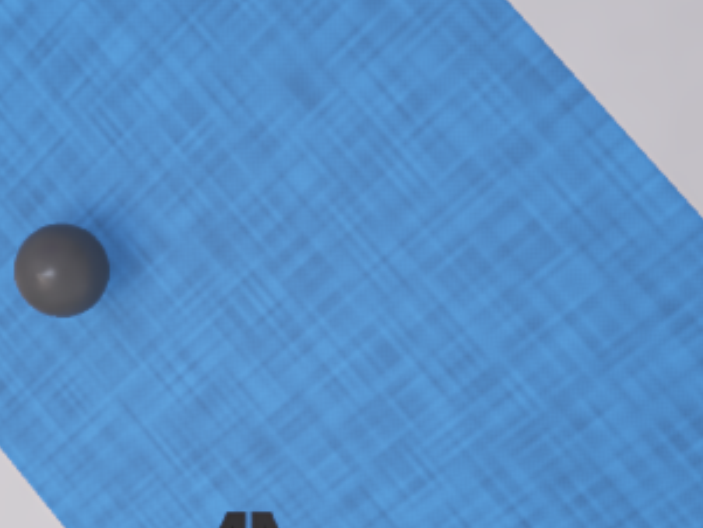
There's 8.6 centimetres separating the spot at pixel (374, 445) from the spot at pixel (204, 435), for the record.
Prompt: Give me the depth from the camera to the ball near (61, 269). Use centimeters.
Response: 45.8

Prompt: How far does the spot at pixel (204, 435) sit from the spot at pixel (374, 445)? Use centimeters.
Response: 8.6

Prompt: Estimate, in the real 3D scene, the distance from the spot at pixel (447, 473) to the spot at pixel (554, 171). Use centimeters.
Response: 14.6

